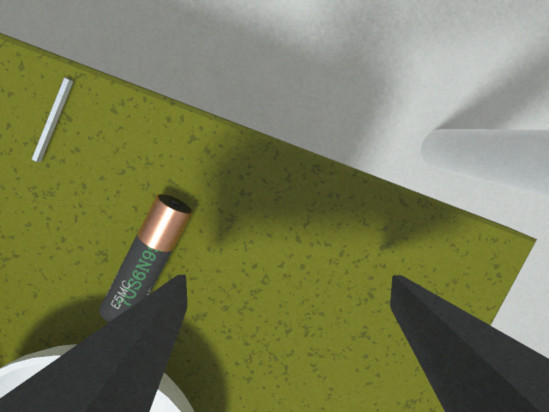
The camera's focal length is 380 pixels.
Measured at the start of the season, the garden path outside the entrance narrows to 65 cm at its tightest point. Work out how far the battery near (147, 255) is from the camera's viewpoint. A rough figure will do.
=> 17 cm.
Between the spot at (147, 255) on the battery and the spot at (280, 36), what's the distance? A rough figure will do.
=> 77 cm.
